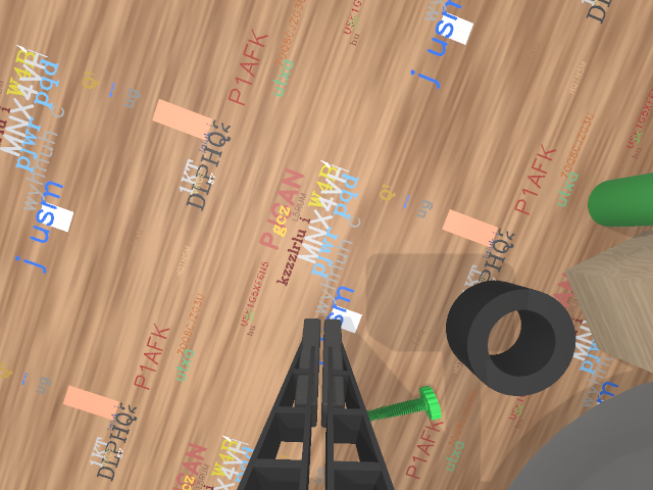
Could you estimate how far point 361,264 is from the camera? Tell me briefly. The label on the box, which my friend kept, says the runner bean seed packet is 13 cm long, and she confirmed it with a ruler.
The camera sees point 361,264 at a depth of 12.5 cm.
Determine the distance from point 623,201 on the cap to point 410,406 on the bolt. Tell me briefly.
Point 623,201 on the cap and point 410,406 on the bolt are 14.2 cm apart.
